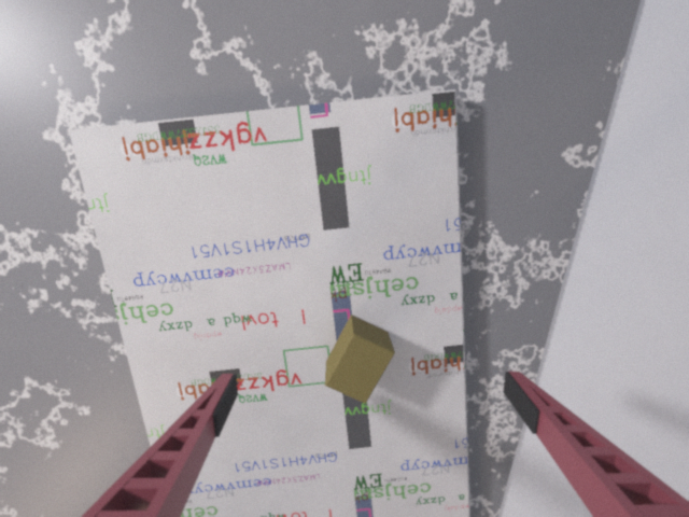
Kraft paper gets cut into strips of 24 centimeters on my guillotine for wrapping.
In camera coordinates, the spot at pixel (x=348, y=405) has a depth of 17.3 centimeters.
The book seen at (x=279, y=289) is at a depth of 16 centimeters.
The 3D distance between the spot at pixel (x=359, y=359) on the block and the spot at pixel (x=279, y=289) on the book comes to 4.6 centimeters.
